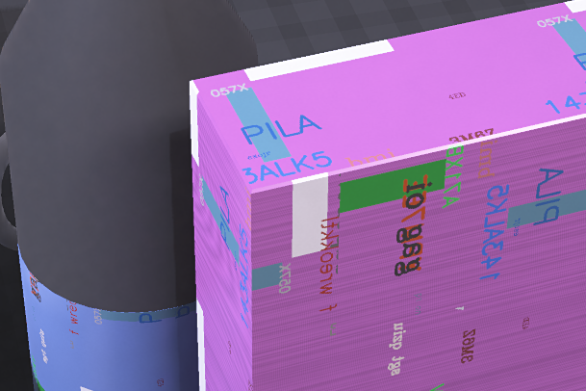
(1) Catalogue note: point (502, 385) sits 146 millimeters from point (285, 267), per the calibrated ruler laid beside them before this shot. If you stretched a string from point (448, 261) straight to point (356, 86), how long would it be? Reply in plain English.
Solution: 82 millimeters
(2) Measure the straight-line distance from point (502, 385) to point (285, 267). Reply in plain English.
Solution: I get 146 millimeters.
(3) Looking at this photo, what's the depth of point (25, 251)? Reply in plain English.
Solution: Depth: 934 millimeters.
